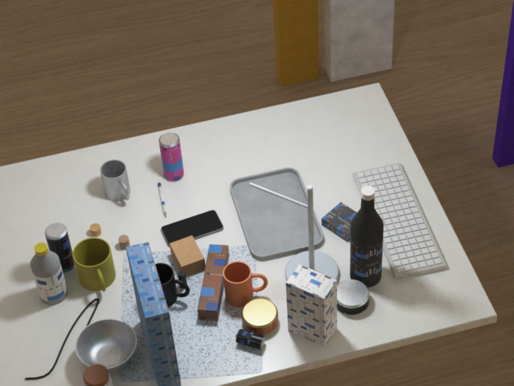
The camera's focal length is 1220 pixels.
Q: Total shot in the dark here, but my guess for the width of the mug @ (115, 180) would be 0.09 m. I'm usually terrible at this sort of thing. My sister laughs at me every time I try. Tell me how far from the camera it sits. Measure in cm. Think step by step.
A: Actual size ~ 6.5 cm
Endpoints: (102, 183), (127, 178)
Size in the image = sqrt((127 - 102)**2 + (183 - 178)**2) = 25 px
Depth = focal length * actual size / size in the image = 1220 * 6.5 / 25 = 317.2 cm
